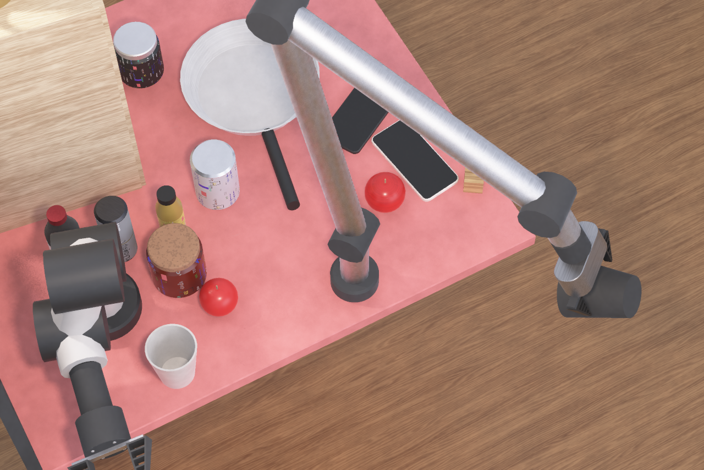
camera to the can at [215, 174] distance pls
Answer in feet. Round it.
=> 8 ft
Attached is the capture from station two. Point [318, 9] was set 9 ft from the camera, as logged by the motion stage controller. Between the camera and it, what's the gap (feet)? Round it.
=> 9 ft
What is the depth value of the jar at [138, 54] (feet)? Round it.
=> 8 ft
